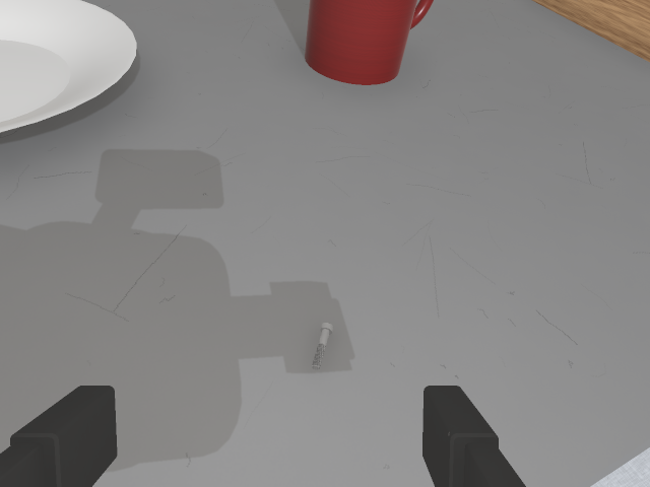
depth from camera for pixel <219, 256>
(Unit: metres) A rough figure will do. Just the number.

0.18

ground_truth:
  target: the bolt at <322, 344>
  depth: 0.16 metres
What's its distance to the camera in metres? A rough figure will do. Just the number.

0.16

